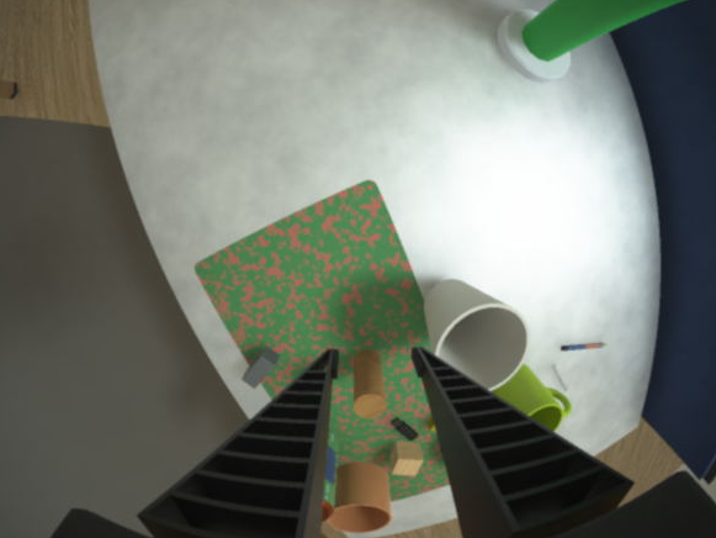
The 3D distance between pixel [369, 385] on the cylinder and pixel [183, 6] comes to 0.477 metres.
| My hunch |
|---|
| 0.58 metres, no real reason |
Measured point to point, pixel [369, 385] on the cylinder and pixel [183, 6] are 0.477 metres apart.
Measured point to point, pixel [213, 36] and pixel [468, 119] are 0.292 metres apart.
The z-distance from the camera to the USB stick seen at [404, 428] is 0.37 metres.
